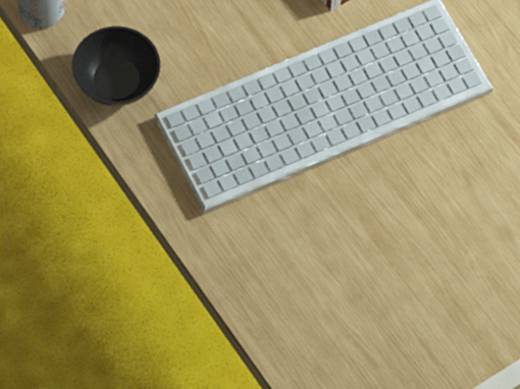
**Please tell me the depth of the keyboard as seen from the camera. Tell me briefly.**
9.5 feet, roughly.

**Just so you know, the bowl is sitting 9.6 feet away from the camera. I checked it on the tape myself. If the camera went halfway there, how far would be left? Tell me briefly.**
That comes to 4.8 feet.

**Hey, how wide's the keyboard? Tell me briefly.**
0.4 feet

